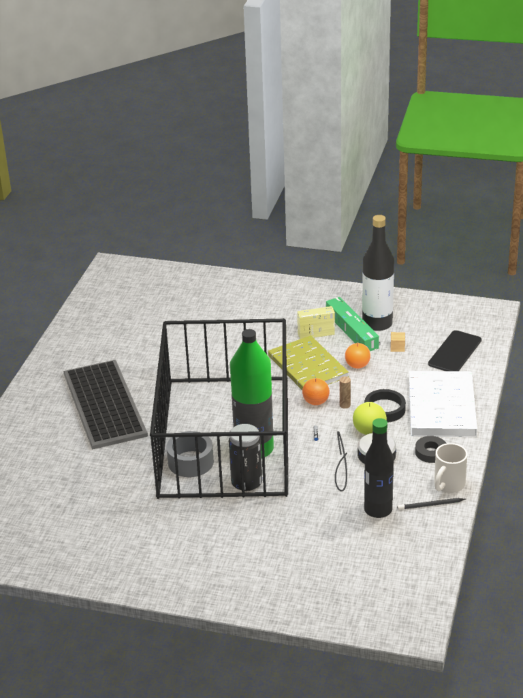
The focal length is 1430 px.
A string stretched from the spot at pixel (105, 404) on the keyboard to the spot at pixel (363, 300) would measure 0.69 m.
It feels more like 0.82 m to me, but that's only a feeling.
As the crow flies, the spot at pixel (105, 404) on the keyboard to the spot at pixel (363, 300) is 0.69 m.
